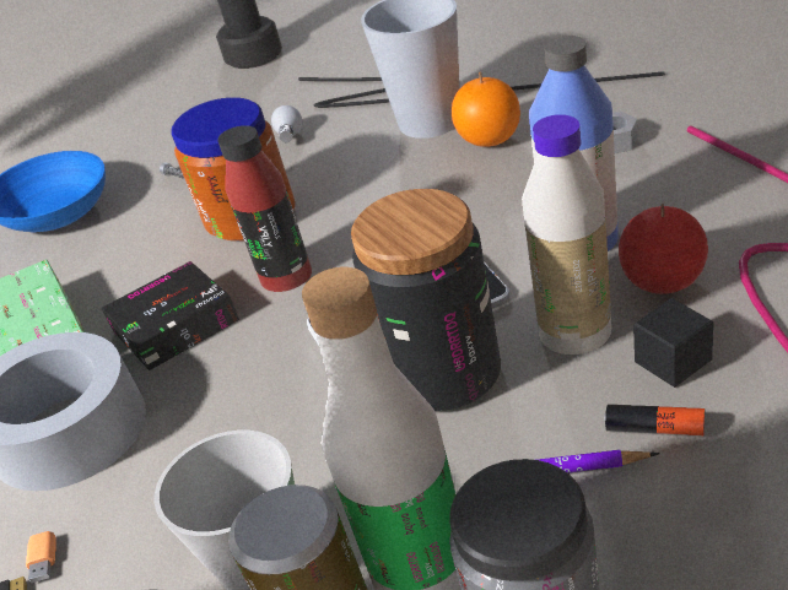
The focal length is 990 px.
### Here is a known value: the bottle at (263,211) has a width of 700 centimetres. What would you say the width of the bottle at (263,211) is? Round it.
700 centimetres can't be right. It looks like about 4 centimetres.

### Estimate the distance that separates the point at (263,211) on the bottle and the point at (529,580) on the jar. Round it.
Approximately 44 centimetres.

